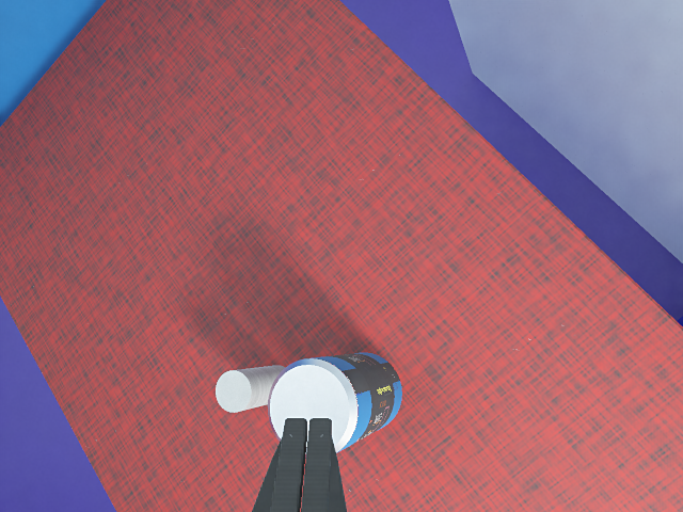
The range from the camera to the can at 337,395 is 366 millimeters.
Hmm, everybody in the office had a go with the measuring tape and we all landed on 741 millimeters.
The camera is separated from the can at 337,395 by 741 millimeters.
